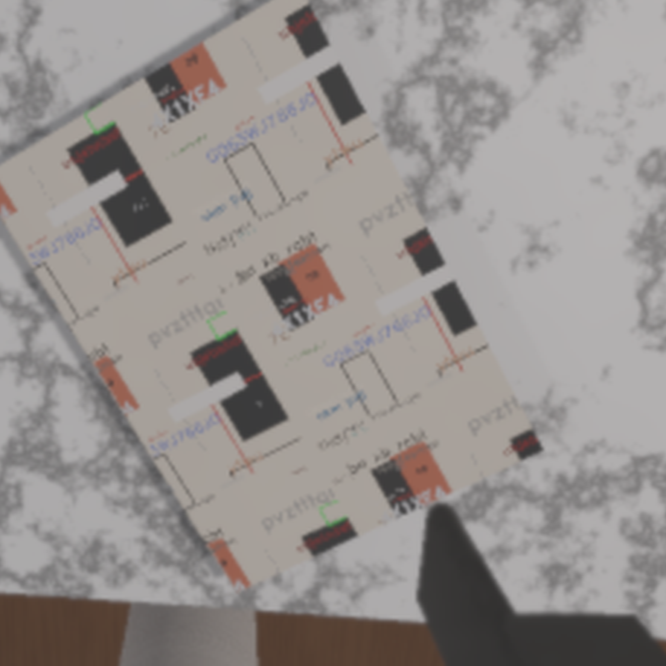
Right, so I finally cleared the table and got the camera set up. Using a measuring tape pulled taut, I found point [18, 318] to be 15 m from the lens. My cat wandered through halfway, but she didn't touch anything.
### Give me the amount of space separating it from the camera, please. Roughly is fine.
That 15 m doesn't fit this picture. I'd estimate 15 inches.

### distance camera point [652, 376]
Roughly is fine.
17 inches

